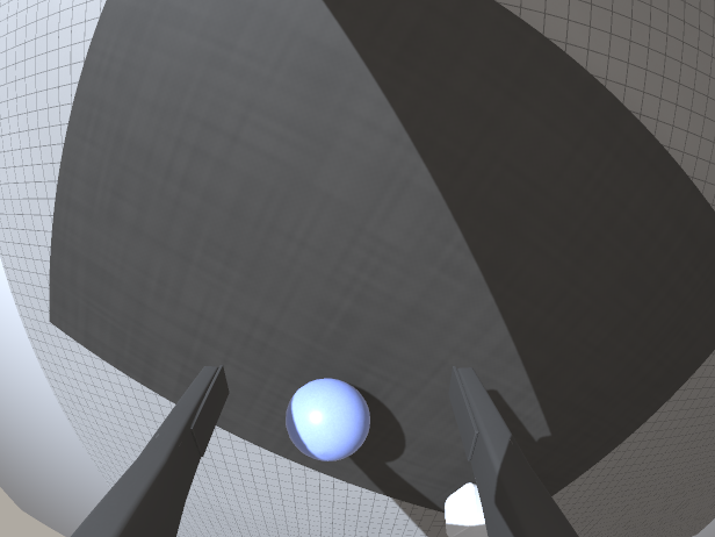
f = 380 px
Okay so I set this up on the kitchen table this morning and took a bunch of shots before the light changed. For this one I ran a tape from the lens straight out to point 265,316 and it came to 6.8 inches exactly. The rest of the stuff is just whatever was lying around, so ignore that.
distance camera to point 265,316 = 6.8 inches
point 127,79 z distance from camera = 5.1 inches
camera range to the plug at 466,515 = 7.8 inches
